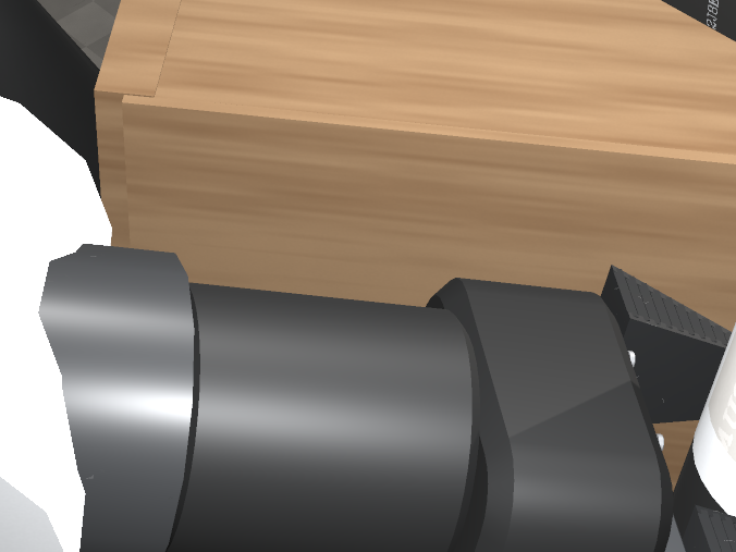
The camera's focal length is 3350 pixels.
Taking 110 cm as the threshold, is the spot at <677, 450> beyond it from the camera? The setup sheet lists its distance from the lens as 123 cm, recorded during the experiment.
Yes.
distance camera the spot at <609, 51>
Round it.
117 cm.
